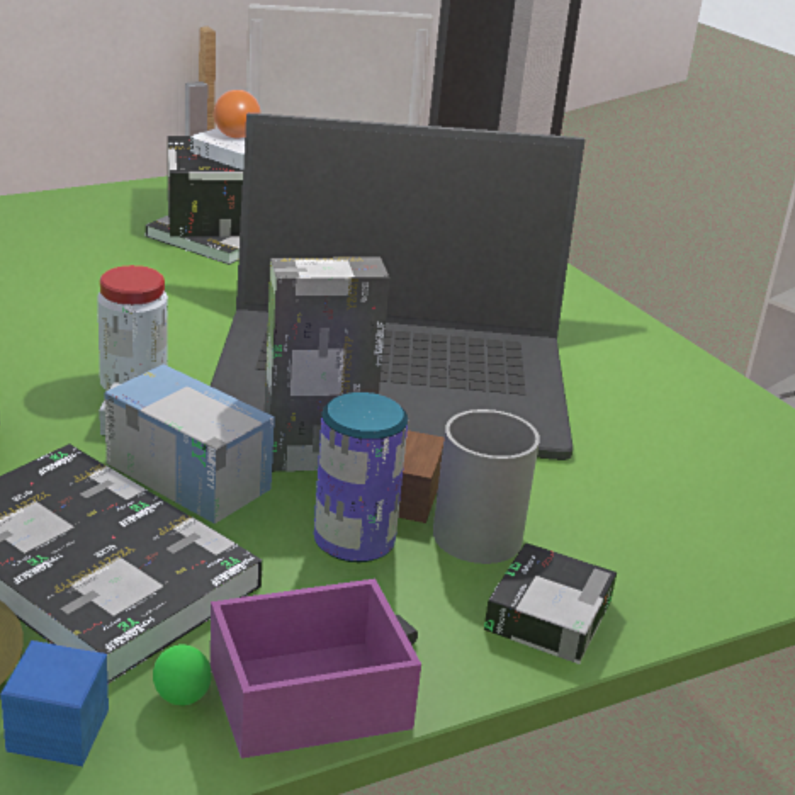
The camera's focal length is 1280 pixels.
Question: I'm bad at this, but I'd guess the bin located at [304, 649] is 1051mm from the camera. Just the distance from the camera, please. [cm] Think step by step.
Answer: Physical size ≈ 13.3 cm
Opposite edges: (216, 682), (412, 648)
Size in the image = sqrt((412 - 216)^2 + (682 - 648)^2) = 199 px
Distance = focal length * physical size / size in the image = 1280 * 13.3 / 199 = 85.5 cm
